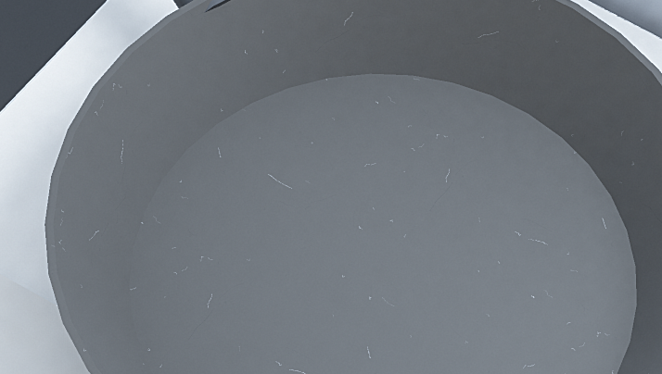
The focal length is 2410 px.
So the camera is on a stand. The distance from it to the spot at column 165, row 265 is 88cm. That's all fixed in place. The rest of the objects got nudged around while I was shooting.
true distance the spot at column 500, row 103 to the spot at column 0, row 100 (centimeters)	99.3
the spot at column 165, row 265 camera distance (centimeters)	88
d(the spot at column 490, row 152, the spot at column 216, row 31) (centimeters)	11.3
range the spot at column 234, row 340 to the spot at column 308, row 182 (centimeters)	7.3
